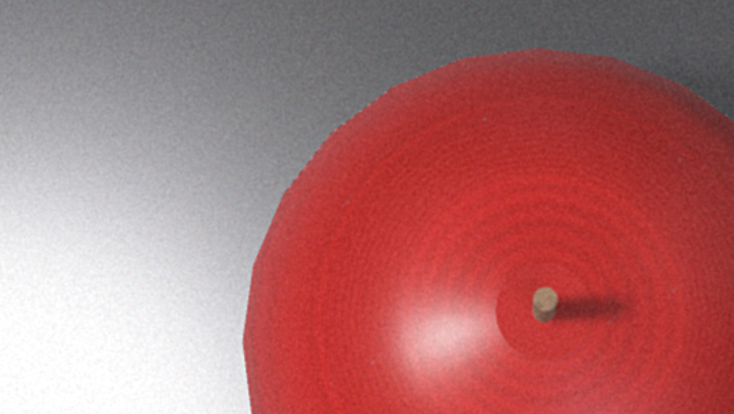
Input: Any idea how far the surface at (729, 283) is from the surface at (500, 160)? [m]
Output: 0.029 meters
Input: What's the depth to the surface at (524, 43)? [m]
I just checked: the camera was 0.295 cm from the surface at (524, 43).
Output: That 0.295 cm doesn't fit this picture. I'd estimate 0.295 meters.
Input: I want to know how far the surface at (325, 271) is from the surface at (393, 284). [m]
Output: 0.01 meters
